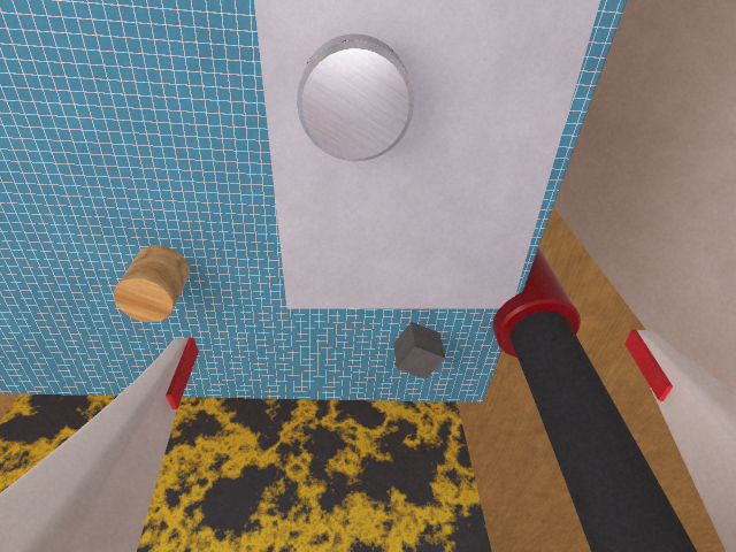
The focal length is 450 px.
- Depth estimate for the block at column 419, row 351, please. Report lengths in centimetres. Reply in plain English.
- The camera is 47.6 cm from the block at column 419, row 351.
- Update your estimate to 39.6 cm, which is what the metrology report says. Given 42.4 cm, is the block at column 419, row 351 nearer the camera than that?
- Yes
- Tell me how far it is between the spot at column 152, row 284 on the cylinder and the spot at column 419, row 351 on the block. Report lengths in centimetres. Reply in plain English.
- It comes to 22 cm.
